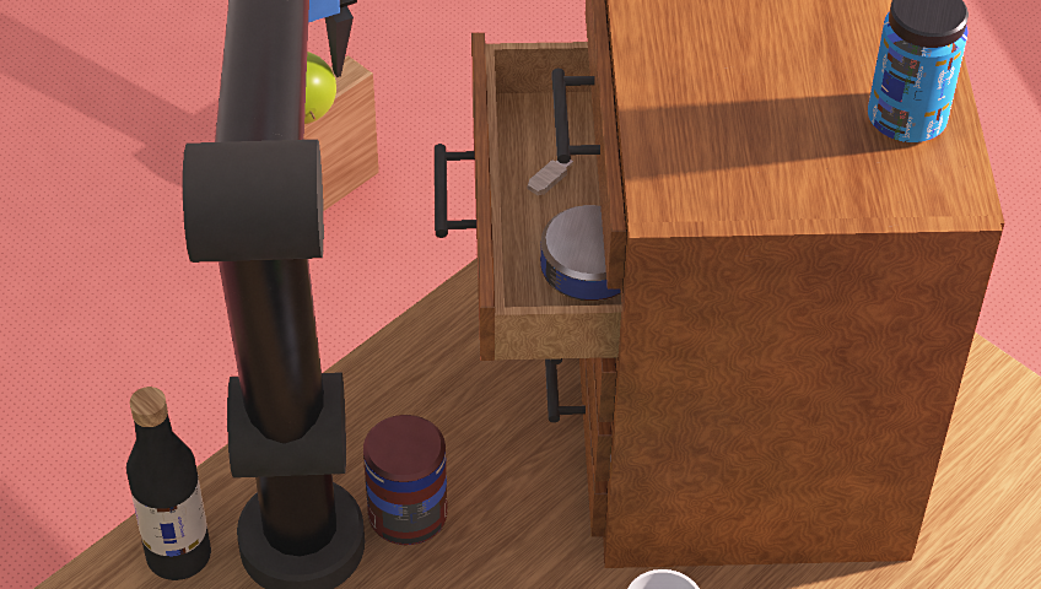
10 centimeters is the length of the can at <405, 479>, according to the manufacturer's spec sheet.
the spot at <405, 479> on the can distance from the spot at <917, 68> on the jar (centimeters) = 48
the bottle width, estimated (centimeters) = 5
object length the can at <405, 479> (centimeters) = 10
